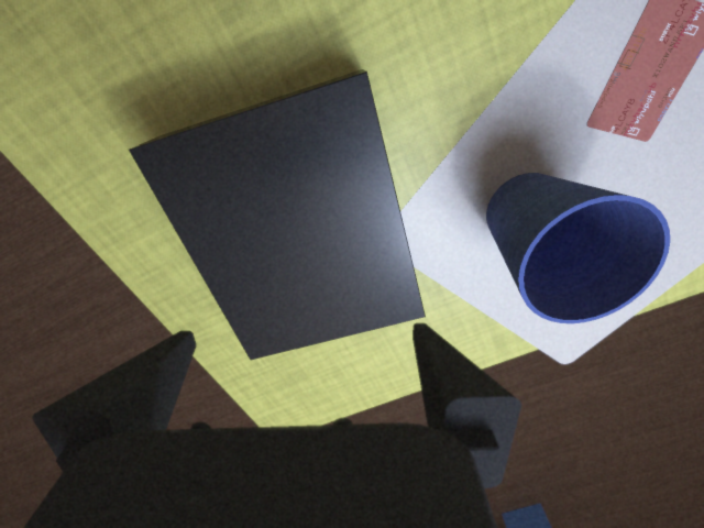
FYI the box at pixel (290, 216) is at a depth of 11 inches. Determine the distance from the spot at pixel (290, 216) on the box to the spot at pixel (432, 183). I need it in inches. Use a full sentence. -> The vector from the spot at pixel (290, 216) on the box to the spot at pixel (432, 183) has a length of 5.2 inches.
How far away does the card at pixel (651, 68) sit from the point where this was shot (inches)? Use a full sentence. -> Seen from the camera, the card at pixel (651, 68) lies at a depth of 11.3 inches.
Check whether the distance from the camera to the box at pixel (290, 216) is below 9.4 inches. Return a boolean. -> False
